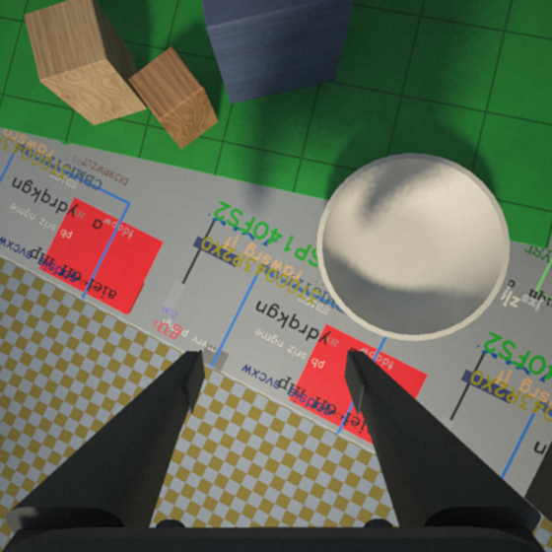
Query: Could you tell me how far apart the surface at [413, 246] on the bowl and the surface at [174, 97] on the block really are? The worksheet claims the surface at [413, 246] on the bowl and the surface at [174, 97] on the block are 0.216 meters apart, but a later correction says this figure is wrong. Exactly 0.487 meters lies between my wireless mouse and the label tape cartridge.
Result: My estimate is 0.166 meters.
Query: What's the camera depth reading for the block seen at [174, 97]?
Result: Close to 0.142 meters.
